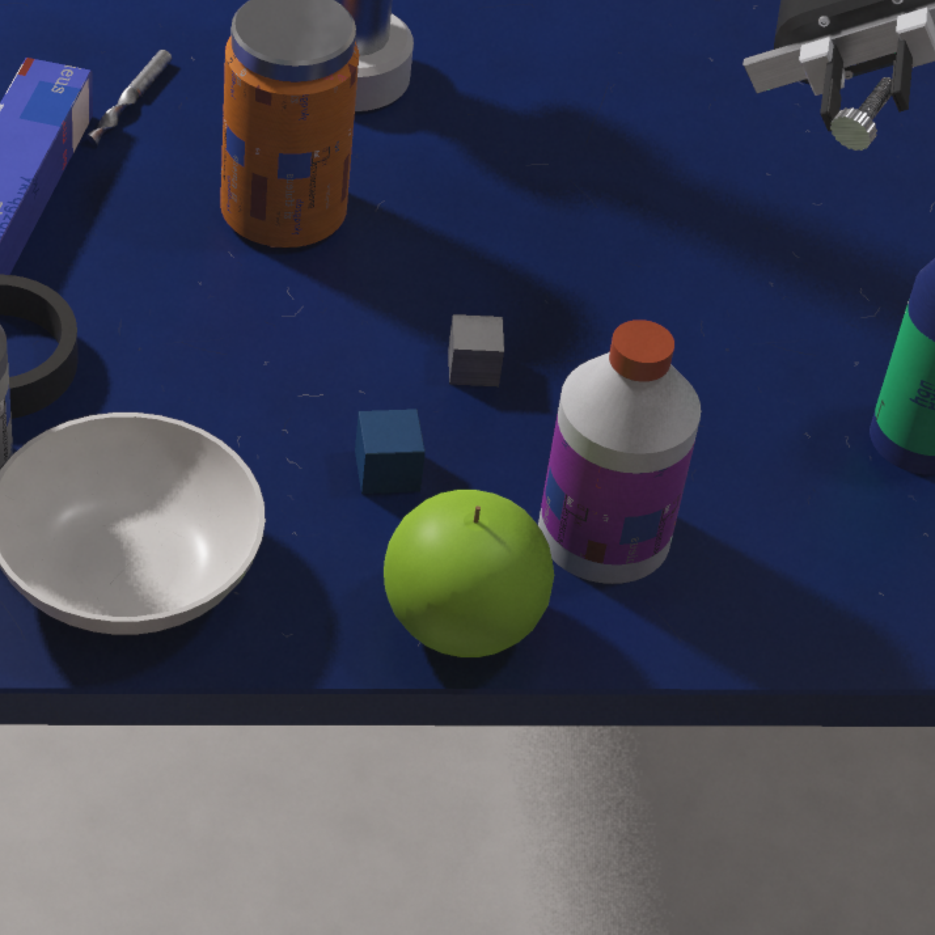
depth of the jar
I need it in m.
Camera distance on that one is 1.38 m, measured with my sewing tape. 1.38
